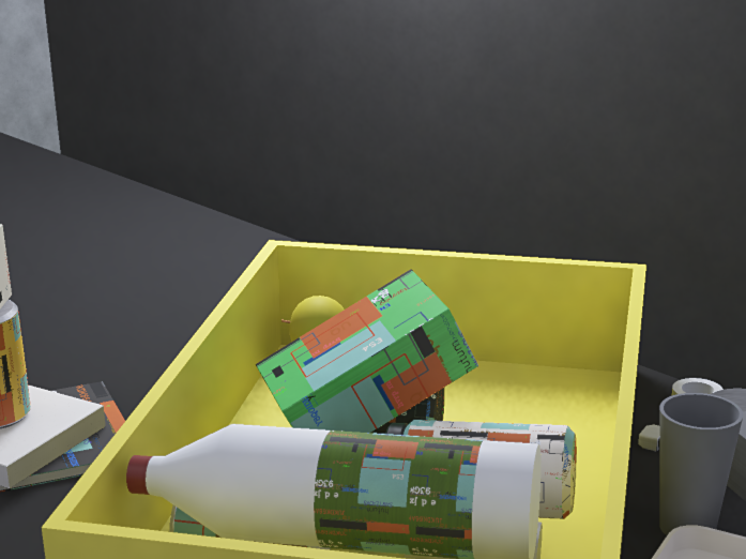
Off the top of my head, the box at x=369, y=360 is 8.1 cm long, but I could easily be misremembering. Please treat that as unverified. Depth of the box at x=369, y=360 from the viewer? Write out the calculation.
Physical size ≈ 16.4 cm
Opposite edges: (285, 415), (451, 313)
Apparent size = √((451 - 285)² + (415 - 313)²) = 195 px
Focal length ≈ 1380 px
Depth = focal length × physical size / apparent size = 1380 × 16.4 / 195 = 116.1 cm
